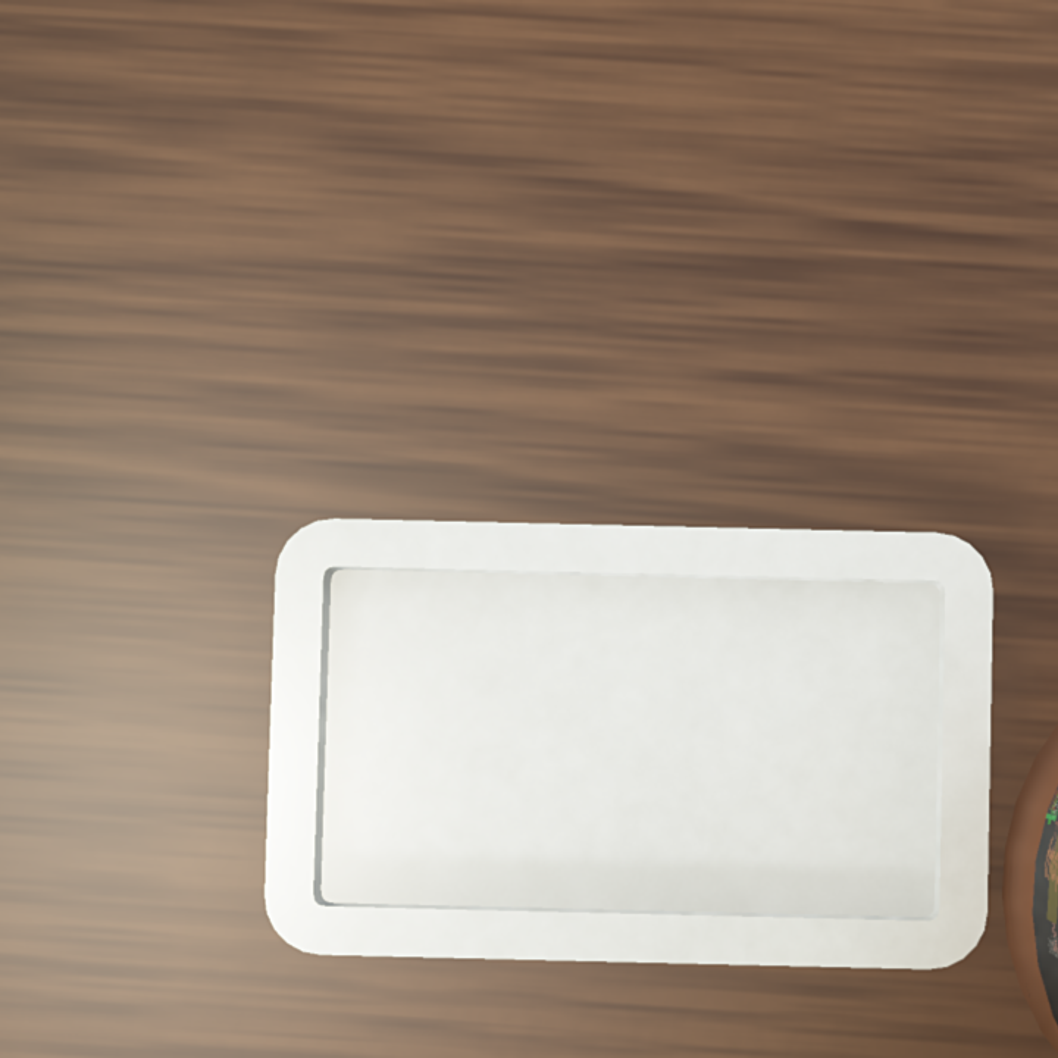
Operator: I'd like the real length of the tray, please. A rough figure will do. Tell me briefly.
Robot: 10 centimeters end to end.
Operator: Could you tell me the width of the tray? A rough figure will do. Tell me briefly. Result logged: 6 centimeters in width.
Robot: 6 centimeters wide.
